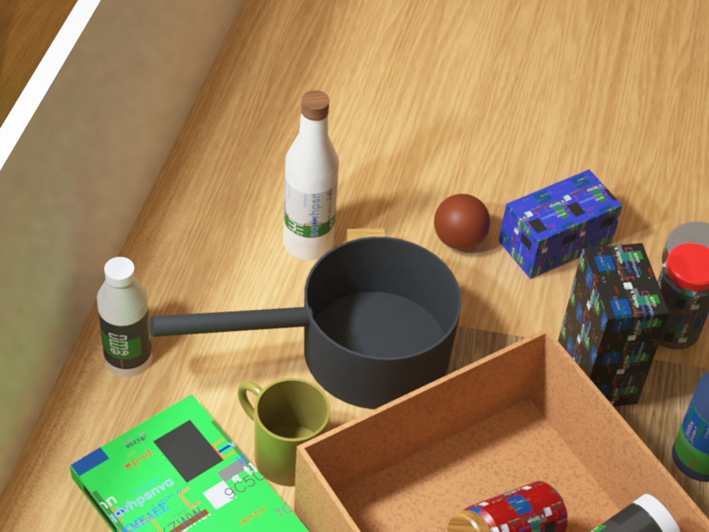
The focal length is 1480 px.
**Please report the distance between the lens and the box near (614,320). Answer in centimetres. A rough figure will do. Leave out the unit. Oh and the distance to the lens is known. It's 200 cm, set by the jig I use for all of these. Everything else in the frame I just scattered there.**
200

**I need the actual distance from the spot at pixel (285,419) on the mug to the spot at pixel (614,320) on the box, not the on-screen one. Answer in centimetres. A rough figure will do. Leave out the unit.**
48

